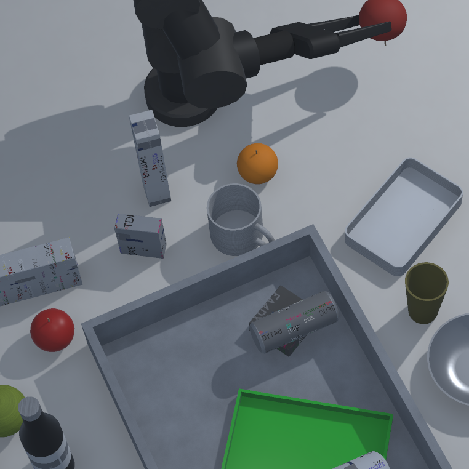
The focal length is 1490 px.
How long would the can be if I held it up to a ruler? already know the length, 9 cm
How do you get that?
True size ≈ 9.0 cm (your figure)
No estimate is needed, so the answer is 9.0 cm.
